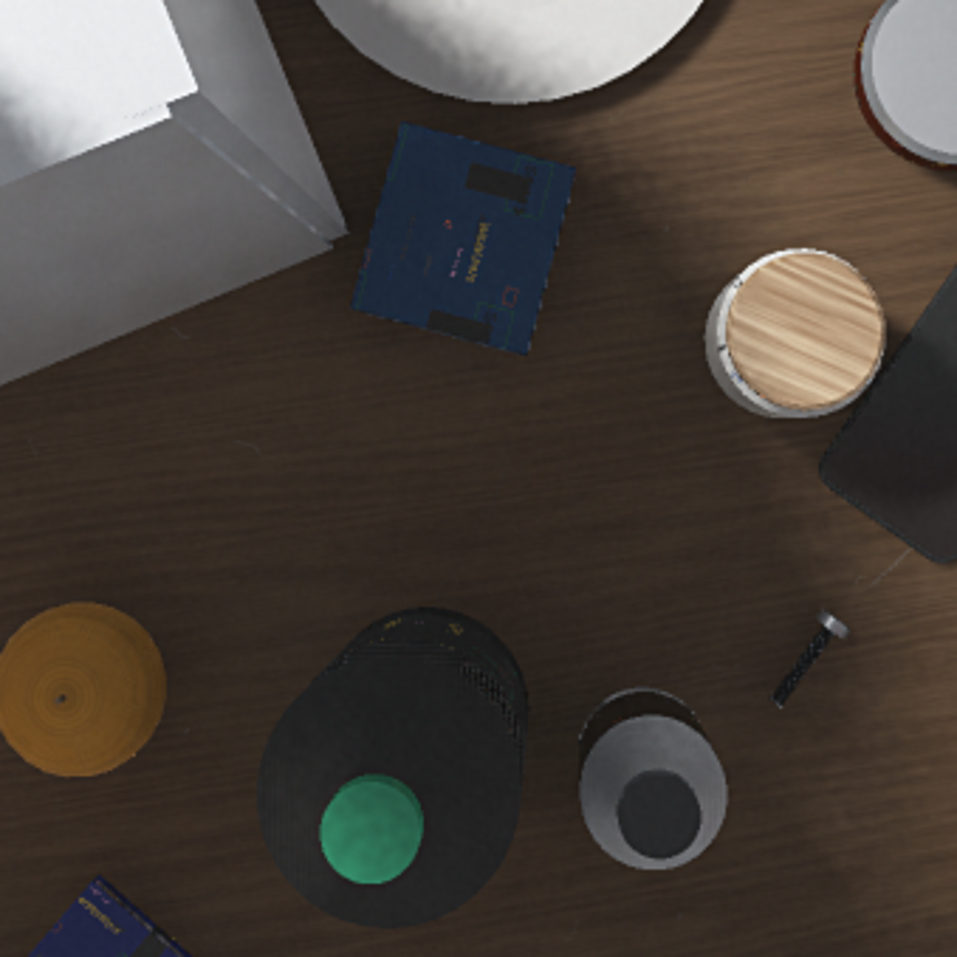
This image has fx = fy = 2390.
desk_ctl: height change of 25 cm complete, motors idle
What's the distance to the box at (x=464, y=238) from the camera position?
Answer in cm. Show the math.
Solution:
Real size ≈ 7.7 cm
Edges: (377, 215), (552, 262)
Size in the image = √((552 − 377)² + (262 − 215)²) = 181 px
Depth = focal length × real size ÷ size in the image = 2390 × 7.7 ÷ 181 = 101.7 cm
